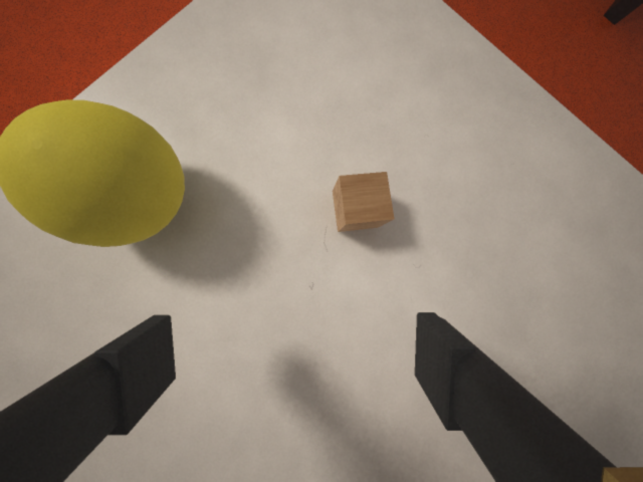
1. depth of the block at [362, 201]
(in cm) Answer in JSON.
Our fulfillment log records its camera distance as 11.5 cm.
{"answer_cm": 11.5}
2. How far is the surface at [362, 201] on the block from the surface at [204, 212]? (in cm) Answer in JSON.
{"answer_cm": 8}
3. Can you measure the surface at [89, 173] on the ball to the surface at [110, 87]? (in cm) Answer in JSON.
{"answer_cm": 9}
